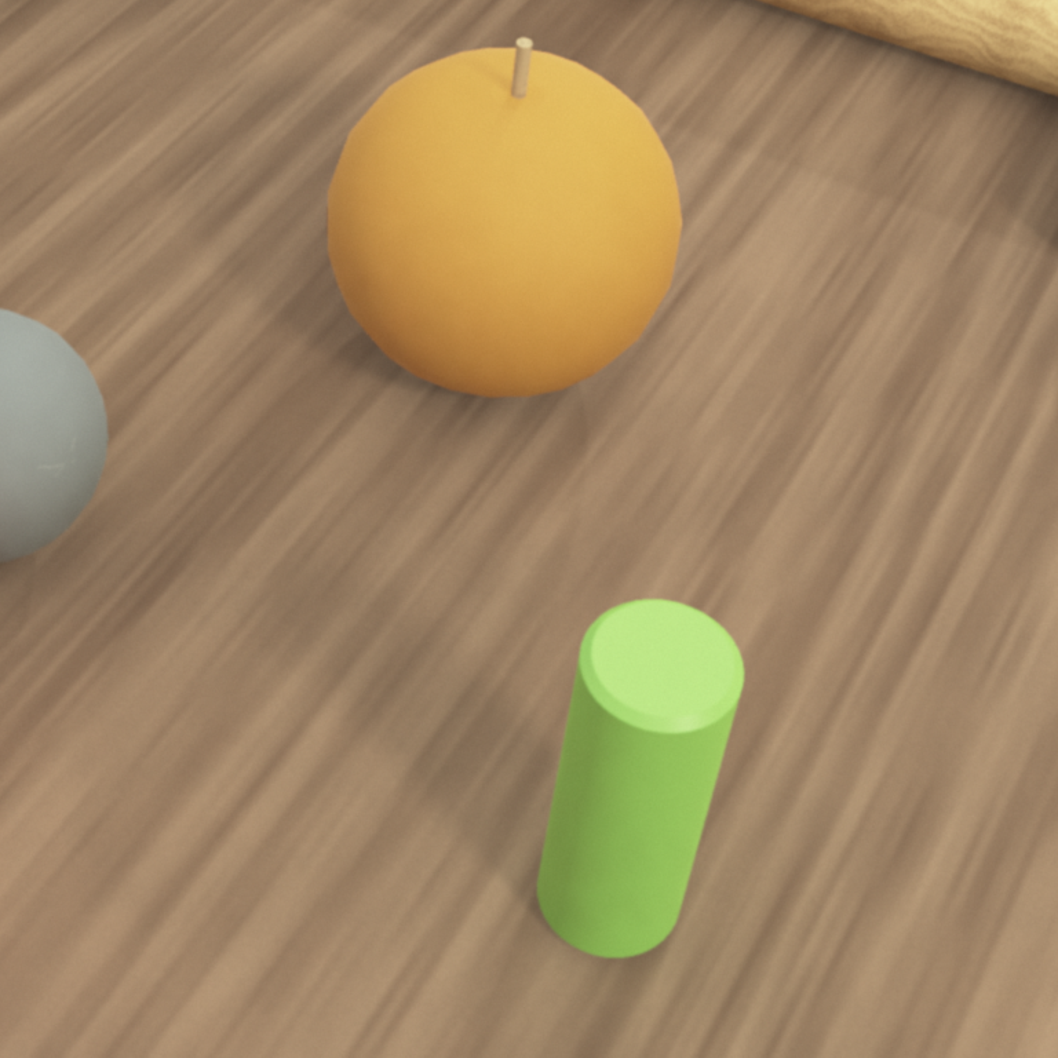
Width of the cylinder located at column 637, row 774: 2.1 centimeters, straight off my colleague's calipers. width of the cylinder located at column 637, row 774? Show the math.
Physical span = 2.1 cm, as given
So the width is 2.1 cm.
